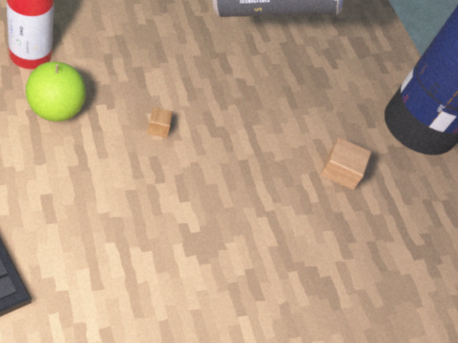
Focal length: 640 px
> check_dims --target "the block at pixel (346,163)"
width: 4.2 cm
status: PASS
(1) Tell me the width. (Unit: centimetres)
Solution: 4.2 cm
